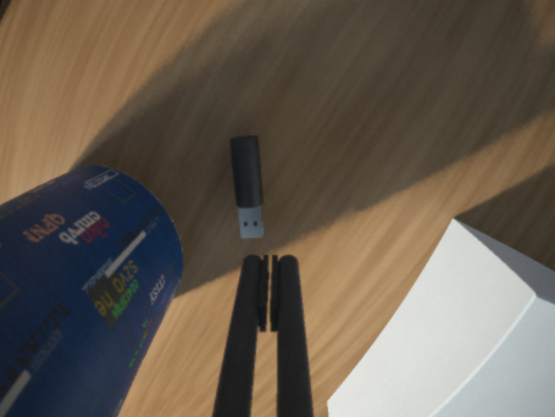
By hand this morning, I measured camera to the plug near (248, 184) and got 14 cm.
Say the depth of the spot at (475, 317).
11.3 cm
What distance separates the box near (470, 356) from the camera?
10.5 cm
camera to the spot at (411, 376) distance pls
13.6 cm
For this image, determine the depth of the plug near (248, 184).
14 cm
